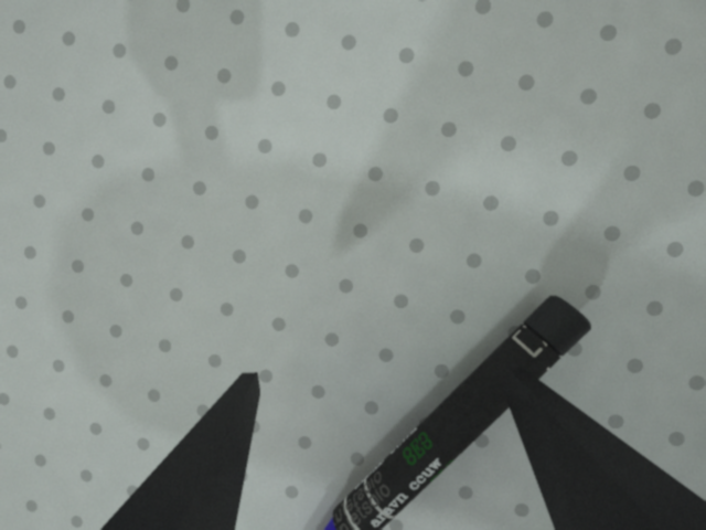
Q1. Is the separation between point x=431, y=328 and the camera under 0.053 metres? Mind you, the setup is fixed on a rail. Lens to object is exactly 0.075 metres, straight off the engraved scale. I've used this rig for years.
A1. No.

